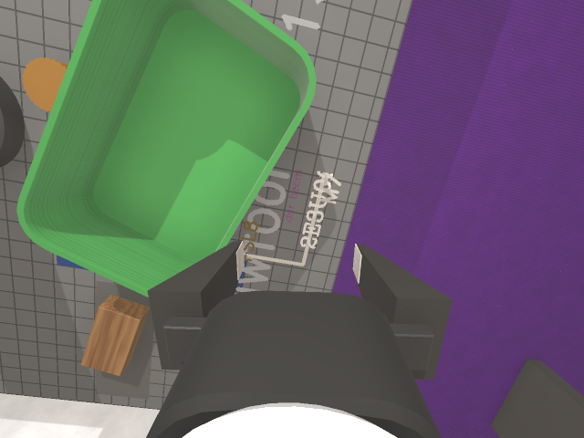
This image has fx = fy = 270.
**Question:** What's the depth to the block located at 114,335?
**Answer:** ~25.3 cm

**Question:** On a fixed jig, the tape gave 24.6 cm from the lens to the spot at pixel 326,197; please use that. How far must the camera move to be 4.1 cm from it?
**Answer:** 20.5 cm

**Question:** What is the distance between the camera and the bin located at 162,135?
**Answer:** ~22.1 cm

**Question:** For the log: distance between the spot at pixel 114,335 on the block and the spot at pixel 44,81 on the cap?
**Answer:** ~21.5 cm

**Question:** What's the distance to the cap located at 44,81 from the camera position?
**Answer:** ~19 cm

